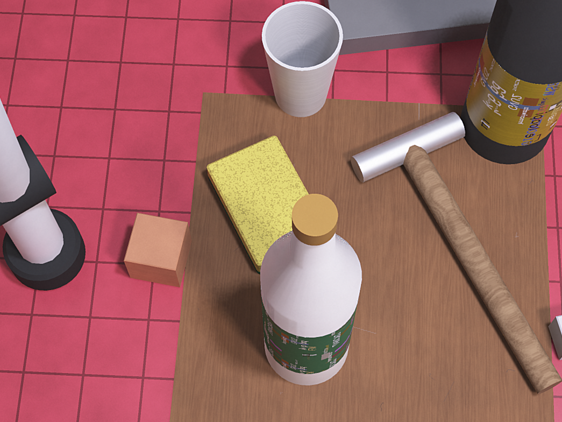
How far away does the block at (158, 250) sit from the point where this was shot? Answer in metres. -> The camera is 0.966 m from the block at (158, 250).
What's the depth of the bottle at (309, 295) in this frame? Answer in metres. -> It's roughly 0.773 m from the lens.
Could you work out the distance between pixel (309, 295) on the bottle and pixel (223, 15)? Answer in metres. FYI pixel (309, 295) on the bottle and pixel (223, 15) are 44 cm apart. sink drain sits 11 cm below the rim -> I get 0.44 m.
